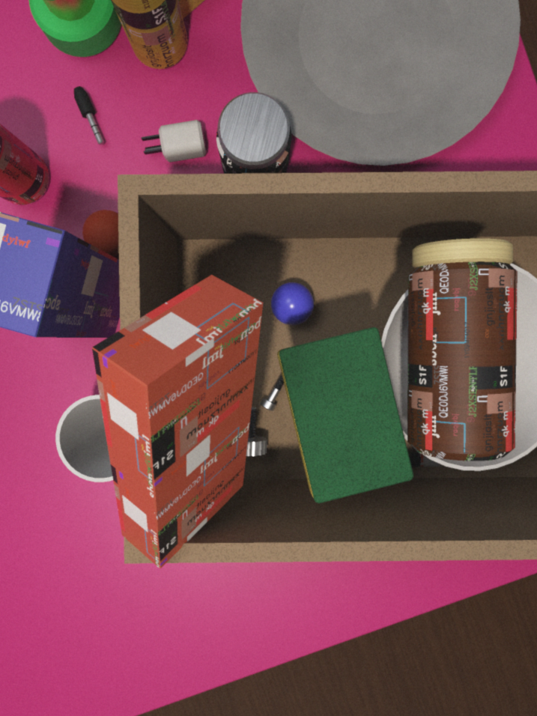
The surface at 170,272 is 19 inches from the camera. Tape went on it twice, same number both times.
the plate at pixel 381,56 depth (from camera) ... 20.3 inches
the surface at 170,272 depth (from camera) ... 19 inches
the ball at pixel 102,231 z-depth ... 19 inches
